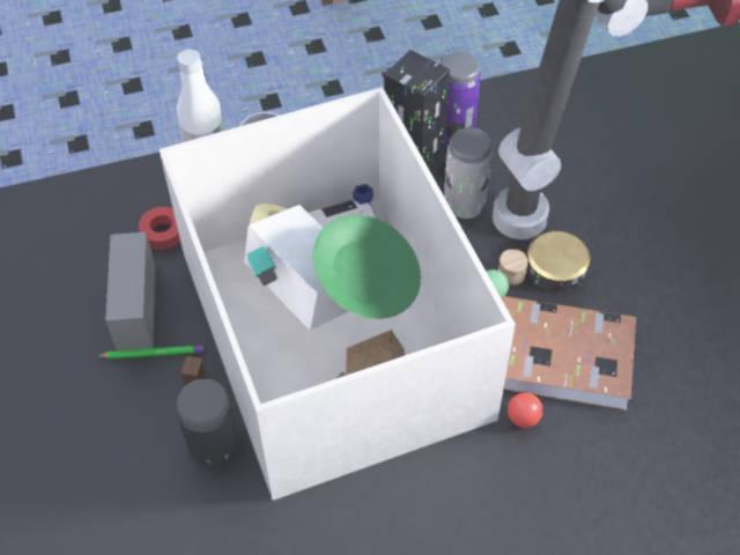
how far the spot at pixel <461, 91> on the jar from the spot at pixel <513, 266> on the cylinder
Roughly 0.27 m.
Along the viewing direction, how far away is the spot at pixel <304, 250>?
Looks like 1.34 m.
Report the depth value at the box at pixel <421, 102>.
Approximately 1.5 m.
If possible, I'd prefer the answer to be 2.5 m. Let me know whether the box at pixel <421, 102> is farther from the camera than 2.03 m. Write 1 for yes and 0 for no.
0
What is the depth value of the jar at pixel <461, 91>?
Its depth is about 1.56 m.
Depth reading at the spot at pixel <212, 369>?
It's 1.44 m away.
